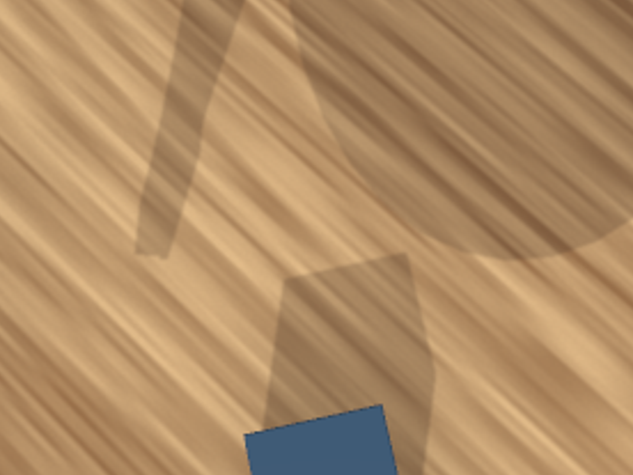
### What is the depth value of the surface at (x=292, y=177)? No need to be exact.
Roughly 22 cm.

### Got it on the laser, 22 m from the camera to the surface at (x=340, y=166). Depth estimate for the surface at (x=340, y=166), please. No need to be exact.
That 22 m doesn't fit this picture. I'd estimate 22 cm.

